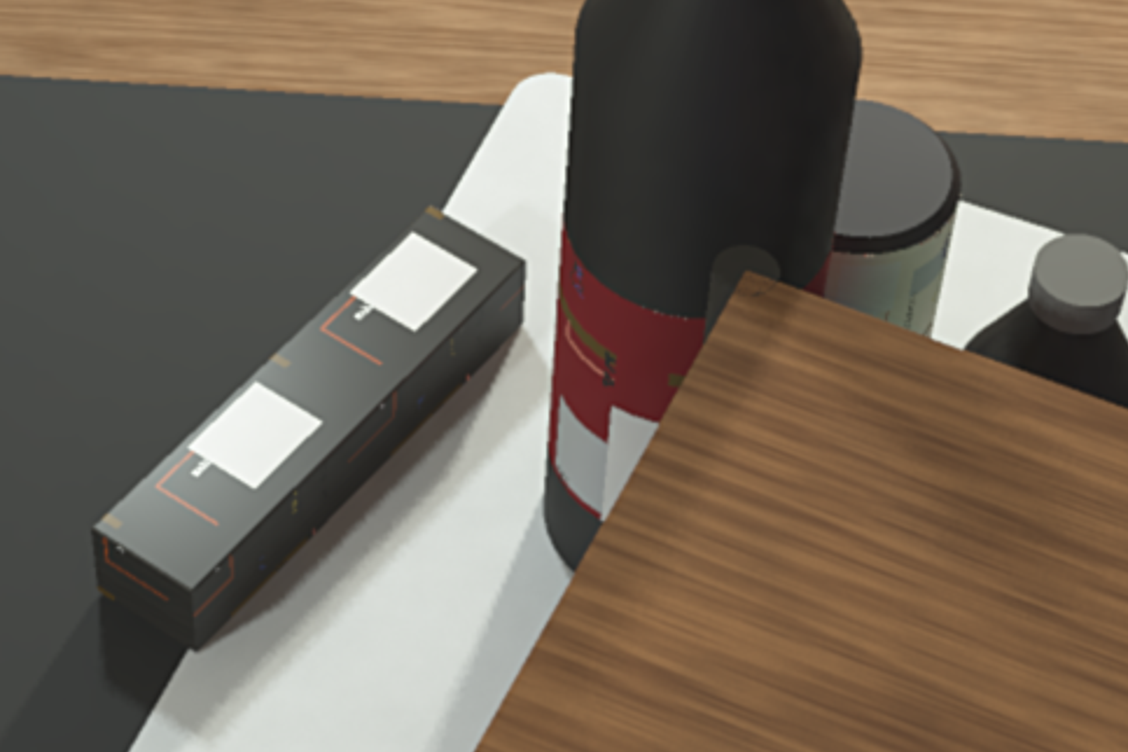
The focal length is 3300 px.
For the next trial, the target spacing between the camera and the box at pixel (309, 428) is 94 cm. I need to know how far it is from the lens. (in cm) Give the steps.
Physical size ~ 19.5 cm
Opposite edges: (126, 607), (493, 240)
Size in pixels = sqrt((493 - 126)**2 + (607 - 240)**2) = 519 px
Depth = focal length * physical size / size in pixels = 3300 * 19.5 / 519 = 124.0 cm
